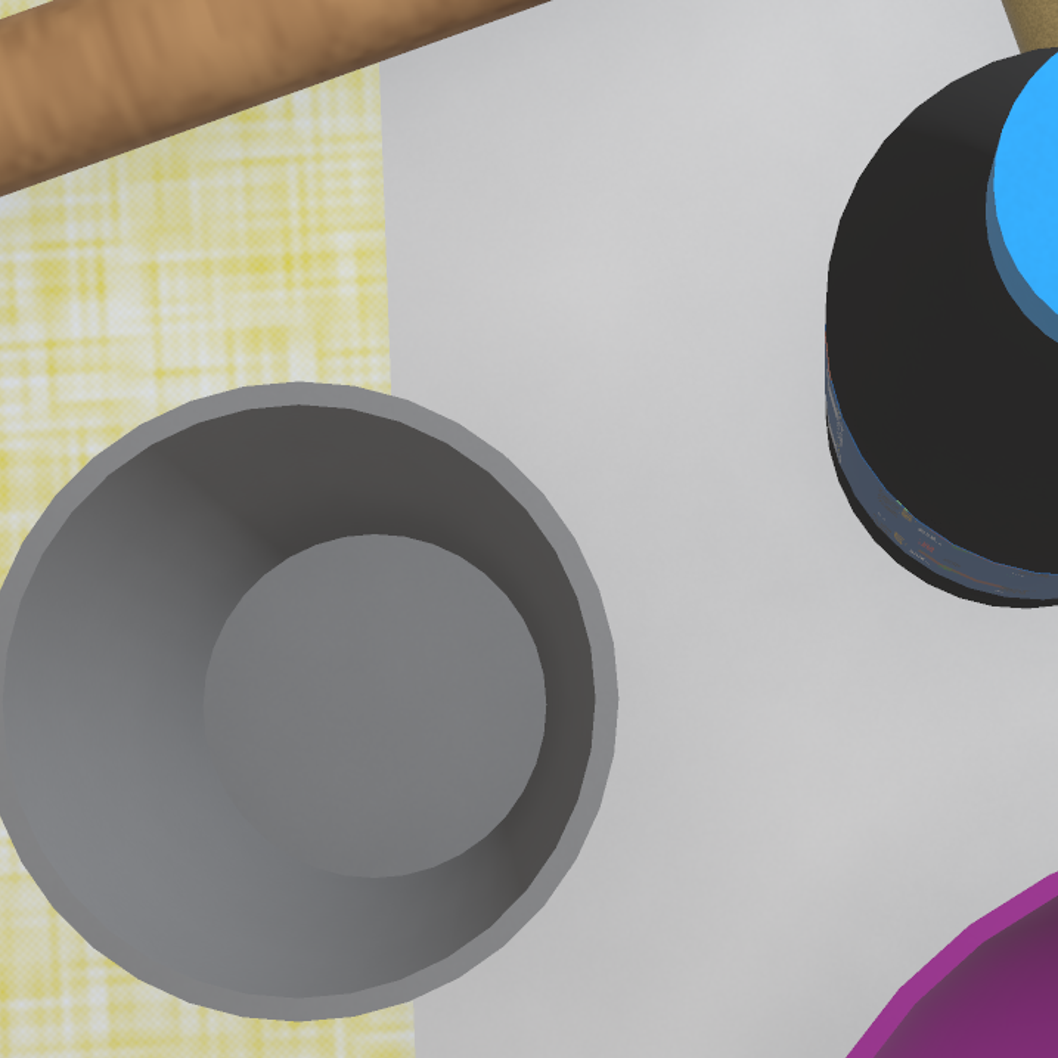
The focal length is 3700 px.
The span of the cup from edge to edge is 8.2 centimetres.
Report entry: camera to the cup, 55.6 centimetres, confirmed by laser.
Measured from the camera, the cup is 55.6 centimetres away.
